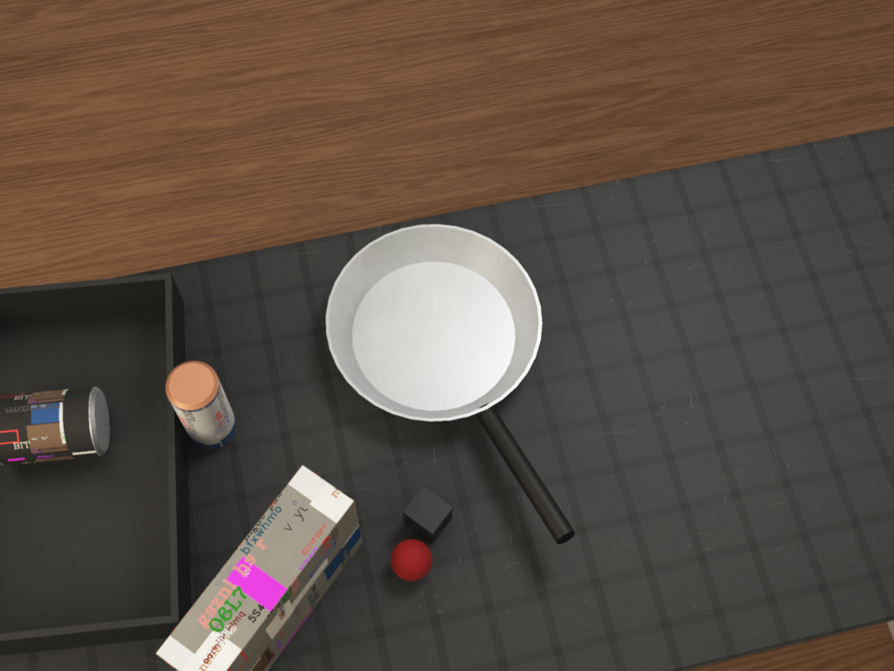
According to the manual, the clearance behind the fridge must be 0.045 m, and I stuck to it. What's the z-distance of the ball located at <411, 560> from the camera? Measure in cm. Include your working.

True span ≈ 4.1 cm
Edge pixels: (391, 559), (431, 559)
Span in the image = 431 − 391 = 40 px
Focal length ≈ 1190 px
Distance = focal length × true span / span in the image = 1190 × 4.1 / 40 = 122.0 cm
